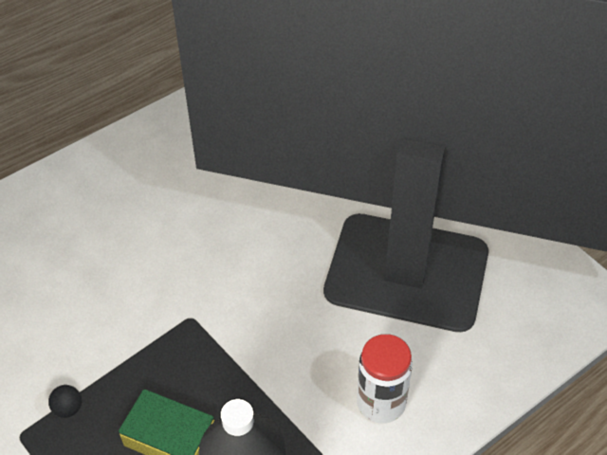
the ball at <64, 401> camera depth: 122.1 centimeters.
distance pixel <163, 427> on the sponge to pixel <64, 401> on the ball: 13.5 centimeters.
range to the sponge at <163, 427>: 119.6 centimeters.
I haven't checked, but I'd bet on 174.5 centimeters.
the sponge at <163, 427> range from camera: 119.6 centimeters.
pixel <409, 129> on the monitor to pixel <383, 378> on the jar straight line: 30.4 centimeters.
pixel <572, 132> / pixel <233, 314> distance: 53.4 centimeters.
